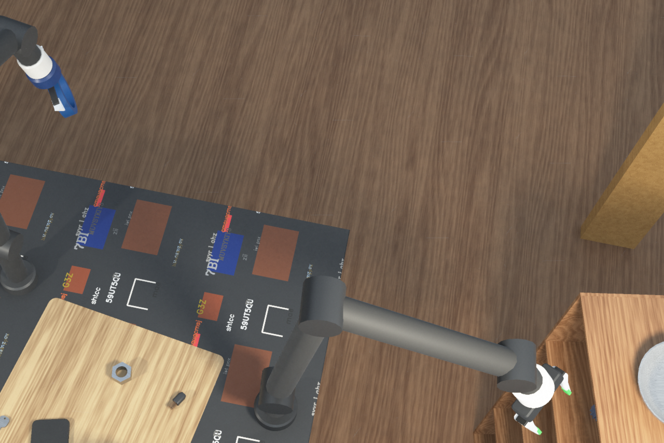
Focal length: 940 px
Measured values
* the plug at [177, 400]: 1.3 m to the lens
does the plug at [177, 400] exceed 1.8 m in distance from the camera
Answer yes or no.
No.

